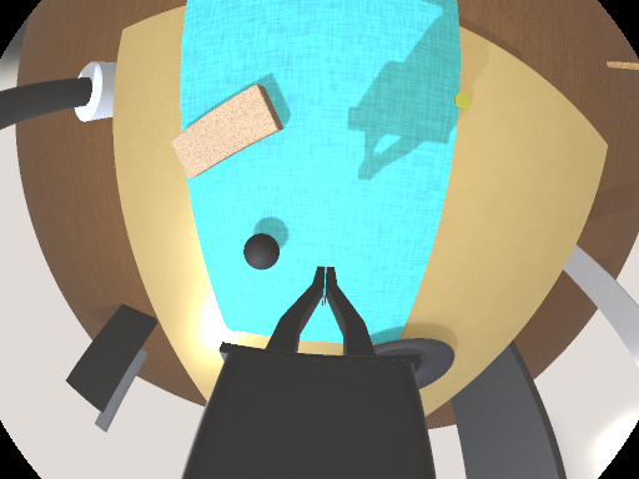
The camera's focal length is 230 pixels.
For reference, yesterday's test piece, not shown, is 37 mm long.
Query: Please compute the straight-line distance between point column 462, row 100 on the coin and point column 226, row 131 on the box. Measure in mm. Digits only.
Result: 228
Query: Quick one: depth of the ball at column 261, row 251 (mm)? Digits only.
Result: 223
